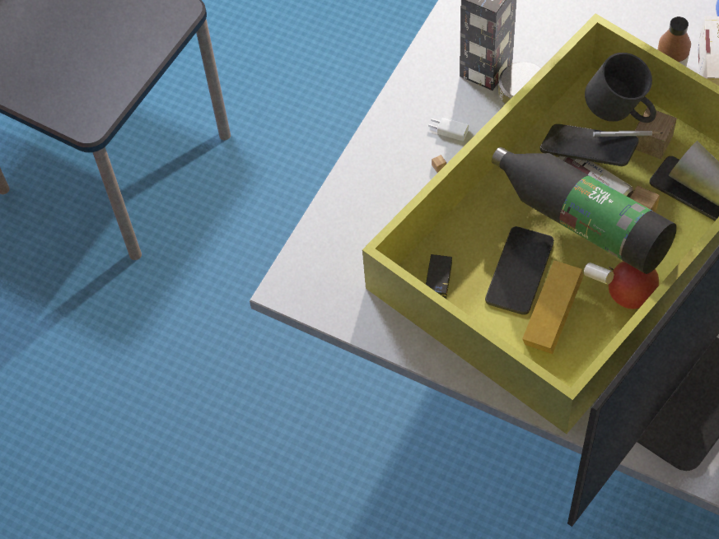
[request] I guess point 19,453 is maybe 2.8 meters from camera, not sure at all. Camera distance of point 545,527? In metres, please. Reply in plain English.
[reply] Seen from the camera, point 545,527 lies at a depth of 2.98 meters.
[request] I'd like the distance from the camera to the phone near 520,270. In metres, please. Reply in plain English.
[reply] The phone near 520,270 sits 2.35 meters from the camera.
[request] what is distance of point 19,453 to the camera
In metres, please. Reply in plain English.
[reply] Relative to the camera, point 19,453 sits at a depth of 3.12 meters.
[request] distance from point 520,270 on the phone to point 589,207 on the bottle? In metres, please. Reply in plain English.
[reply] In the real scene, point 520,270 on the phone and point 589,207 on the bottle are separated by 0.17 meters, point to point.
